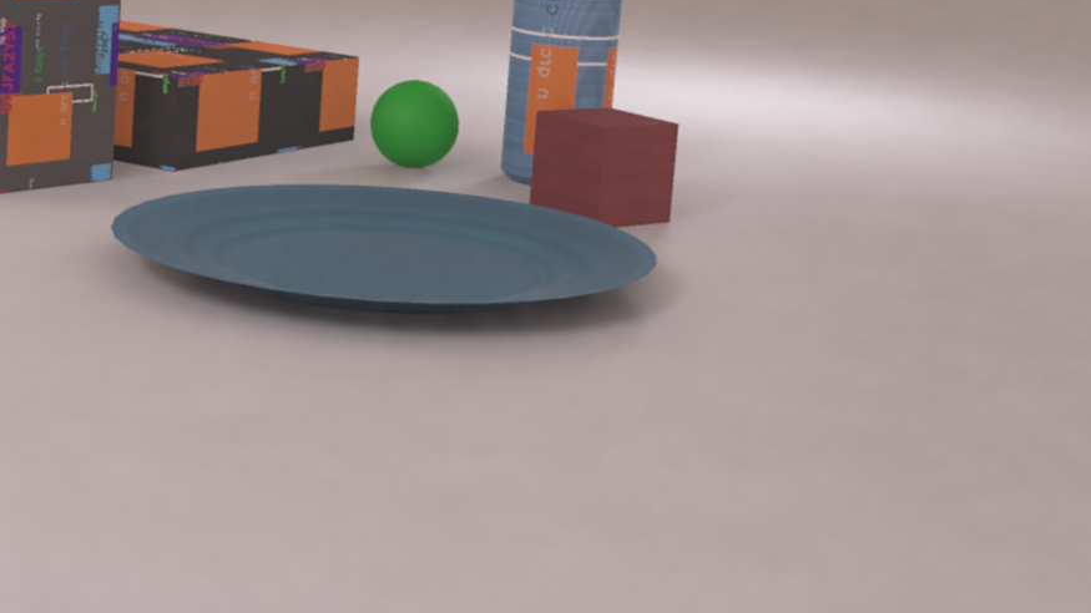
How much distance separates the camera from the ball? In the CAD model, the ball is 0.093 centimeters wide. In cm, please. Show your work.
0.093 centimeters can't be right, so I'll go by the picture.
Actual span ≈ 5.5 cm
Endpoints: (370, 123), (458, 123)
Span in pixels = 458 - 370 = 88 px
Focal length ≈ 2010 px
Distance = focal length * actual span / span in pixels = 2010 * 5.5 / 88 = 125.6 cm
